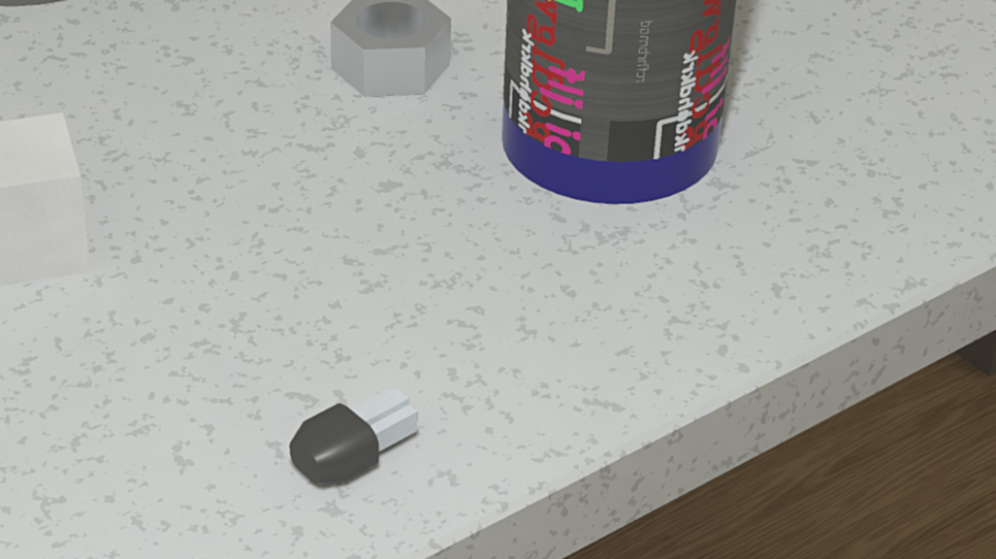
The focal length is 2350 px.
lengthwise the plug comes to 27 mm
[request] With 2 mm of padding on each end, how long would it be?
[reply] Going by the figure you gave, it's 31 mm.
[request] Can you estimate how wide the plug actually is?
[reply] For the plug, the width is 14 mm.
